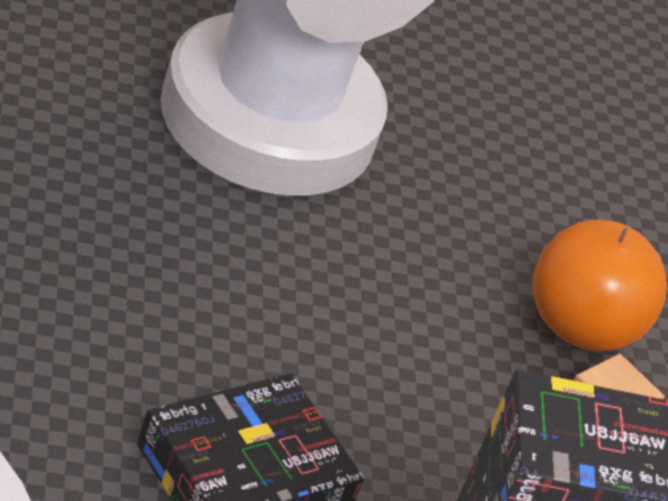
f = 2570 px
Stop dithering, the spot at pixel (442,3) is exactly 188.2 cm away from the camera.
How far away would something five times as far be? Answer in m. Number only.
9.41
